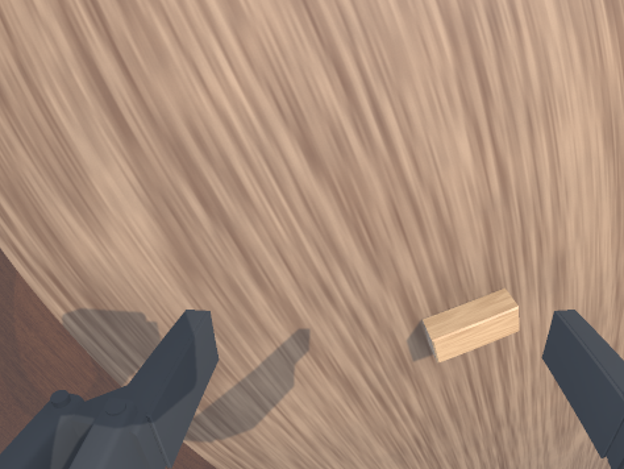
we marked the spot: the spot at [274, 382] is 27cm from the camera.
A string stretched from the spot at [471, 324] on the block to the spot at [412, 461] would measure 19cm.
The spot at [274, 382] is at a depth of 27cm.
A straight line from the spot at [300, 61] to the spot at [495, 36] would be 10cm long.
